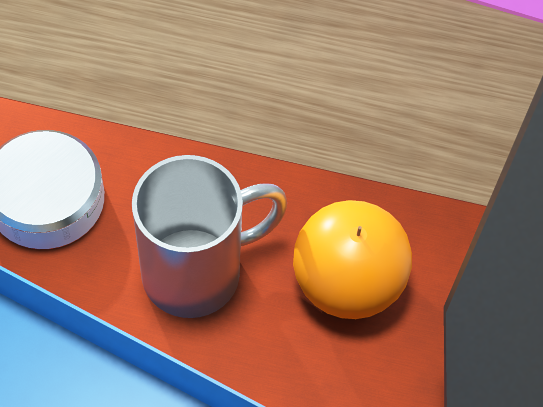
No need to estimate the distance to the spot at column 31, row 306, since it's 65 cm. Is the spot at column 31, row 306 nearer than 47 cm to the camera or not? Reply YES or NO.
NO

